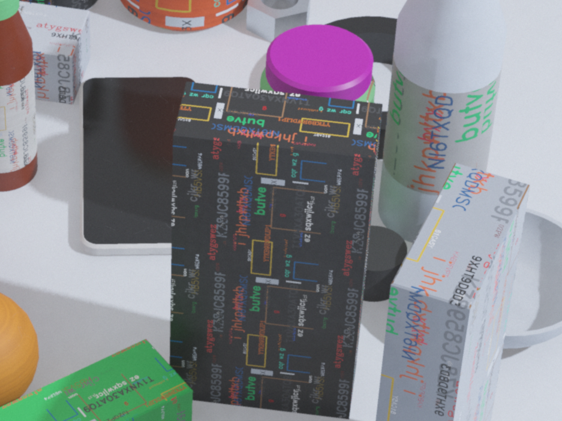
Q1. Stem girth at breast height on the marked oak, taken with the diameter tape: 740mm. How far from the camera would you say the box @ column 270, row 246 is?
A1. The depth is 1078mm.

